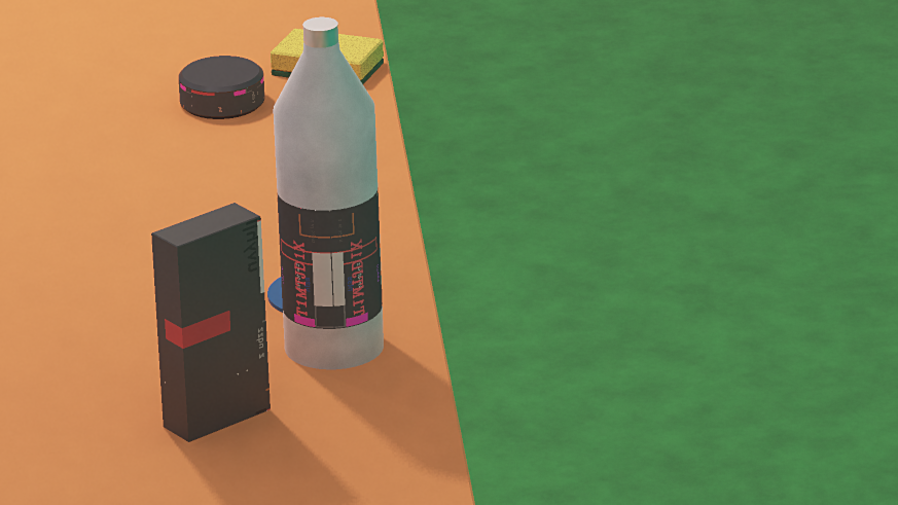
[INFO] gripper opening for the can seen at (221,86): 0.3 feet.
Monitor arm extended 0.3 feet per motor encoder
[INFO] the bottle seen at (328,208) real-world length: 1 foot.
